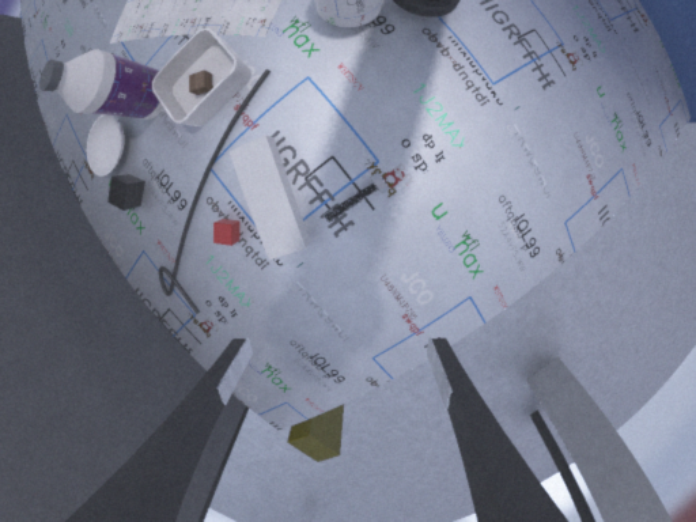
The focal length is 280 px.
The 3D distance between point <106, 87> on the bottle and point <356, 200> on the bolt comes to 12 in.
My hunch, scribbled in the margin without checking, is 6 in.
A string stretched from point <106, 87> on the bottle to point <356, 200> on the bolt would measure 12 in.
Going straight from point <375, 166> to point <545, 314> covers 63 in.
